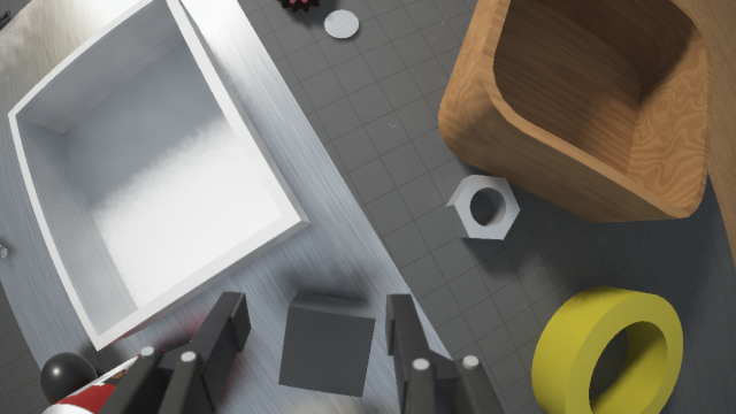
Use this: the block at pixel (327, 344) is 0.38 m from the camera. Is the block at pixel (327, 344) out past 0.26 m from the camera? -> Yes
